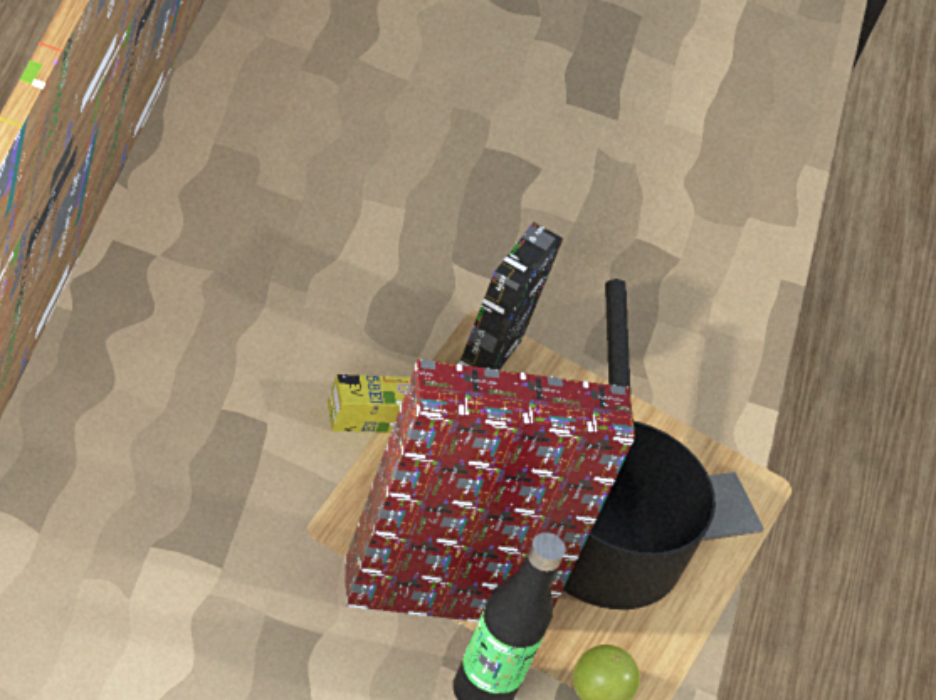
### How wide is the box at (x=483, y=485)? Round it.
0.2 m

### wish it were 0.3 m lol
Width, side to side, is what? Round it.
0.2 m

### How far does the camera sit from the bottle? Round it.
2.5 m

